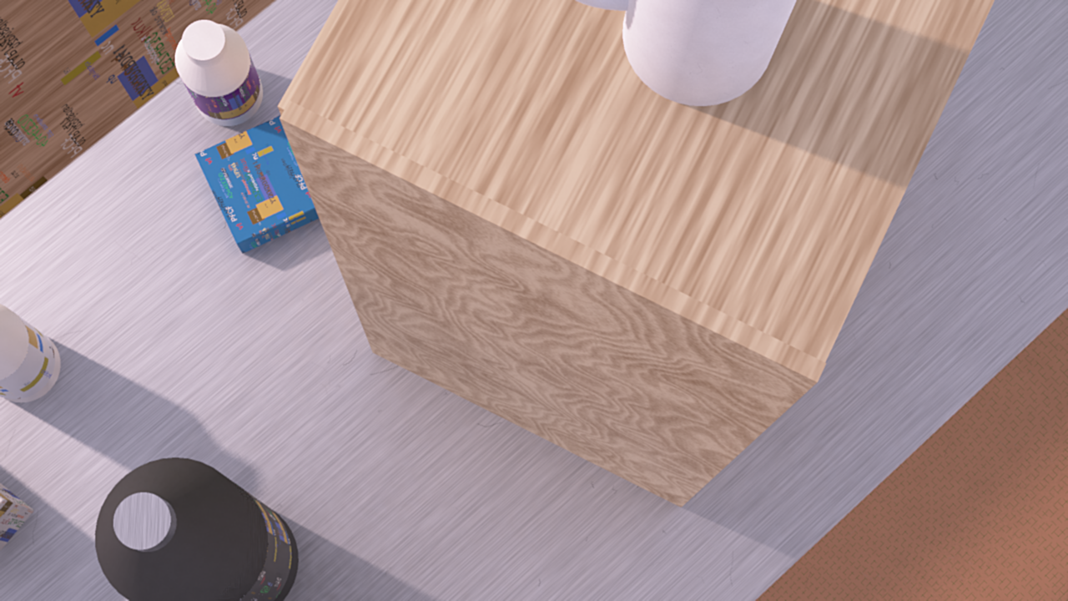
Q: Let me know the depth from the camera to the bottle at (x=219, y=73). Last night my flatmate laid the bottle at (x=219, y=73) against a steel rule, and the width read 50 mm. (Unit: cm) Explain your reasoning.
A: Physical size ≈ 5.0 cm, as given
Edges: (187, 88), (249, 56)
Size in pixels = √((249 − 187)² + (88 − 56)²) = 70 px
Focal length ≈ 1590 px
Depth = focal length × physical size ÷ size in pixels = 1590 × 5.0 ÷ 70 = 113.6 cm
